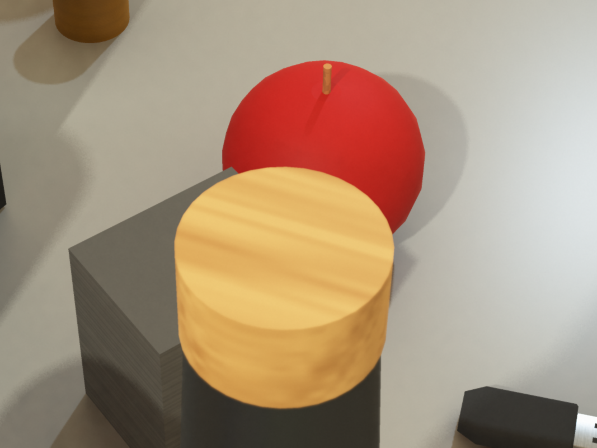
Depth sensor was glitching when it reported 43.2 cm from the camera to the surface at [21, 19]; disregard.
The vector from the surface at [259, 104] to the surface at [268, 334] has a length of 29.3 cm.
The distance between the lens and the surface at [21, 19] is 61.3 cm.
